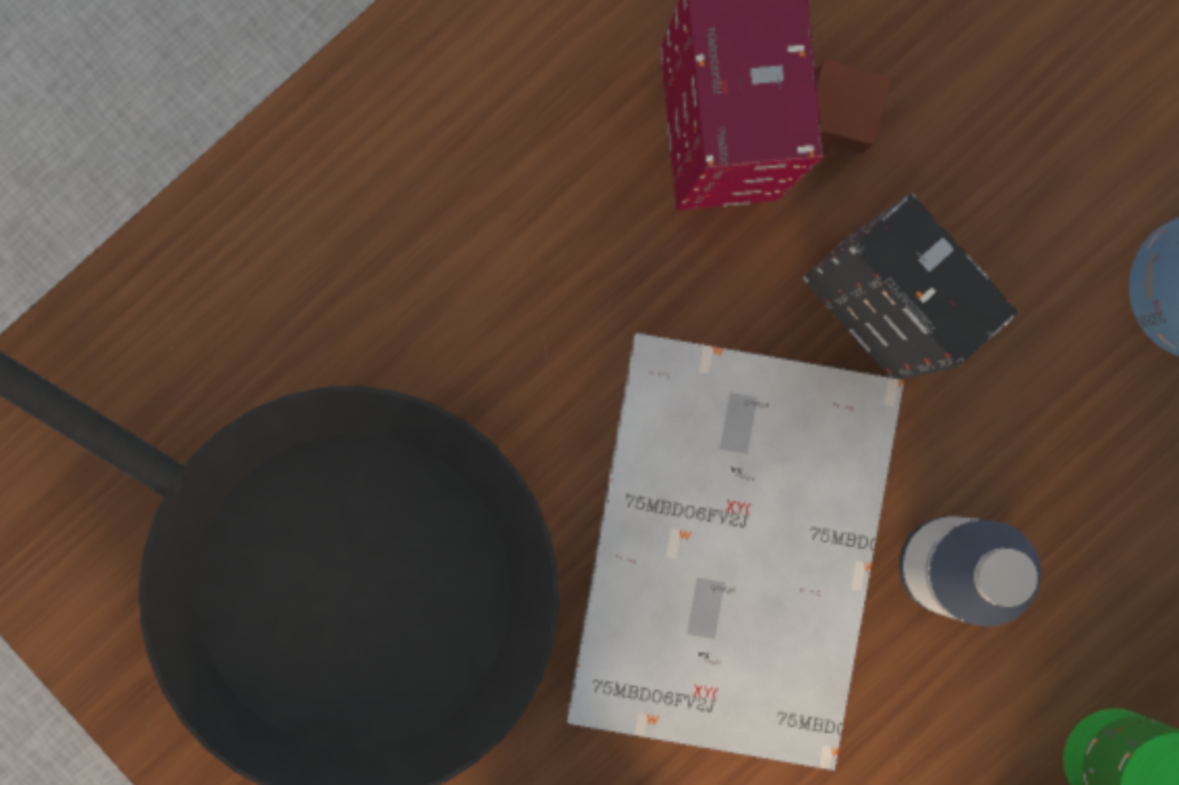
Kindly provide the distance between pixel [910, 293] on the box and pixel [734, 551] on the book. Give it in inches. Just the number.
8.6
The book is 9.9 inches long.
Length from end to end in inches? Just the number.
9.9
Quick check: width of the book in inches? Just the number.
6.8
